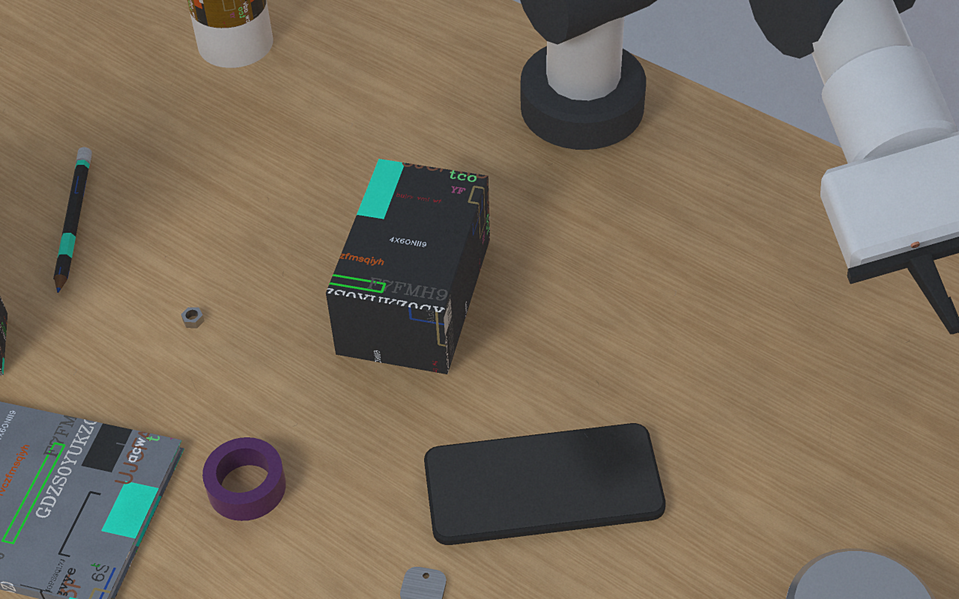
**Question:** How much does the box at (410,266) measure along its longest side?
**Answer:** 13.7 cm.

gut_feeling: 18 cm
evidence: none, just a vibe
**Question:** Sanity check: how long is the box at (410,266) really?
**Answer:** 13.7 cm.

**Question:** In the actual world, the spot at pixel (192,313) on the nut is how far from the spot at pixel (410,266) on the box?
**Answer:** 16.4 cm.

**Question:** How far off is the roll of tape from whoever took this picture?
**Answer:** 88.5 cm.

